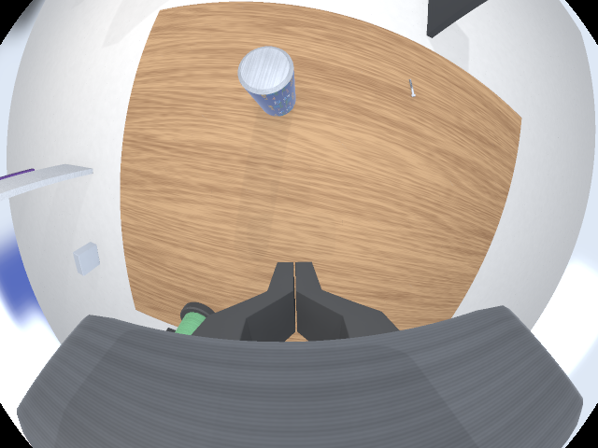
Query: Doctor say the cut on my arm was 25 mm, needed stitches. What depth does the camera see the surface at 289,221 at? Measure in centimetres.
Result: About 34.8 centimetres
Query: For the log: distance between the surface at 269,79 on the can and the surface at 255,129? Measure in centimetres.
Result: About 14.3 centimetres
